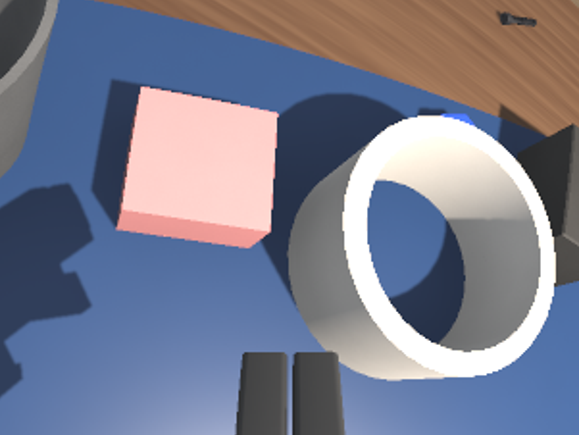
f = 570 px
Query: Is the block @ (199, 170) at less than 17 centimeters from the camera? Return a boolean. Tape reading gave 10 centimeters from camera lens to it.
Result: True
